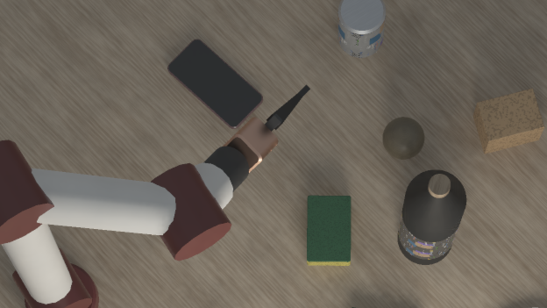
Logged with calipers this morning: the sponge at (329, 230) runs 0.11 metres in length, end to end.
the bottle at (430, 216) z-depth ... 2.04 metres
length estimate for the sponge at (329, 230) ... 0.11 metres
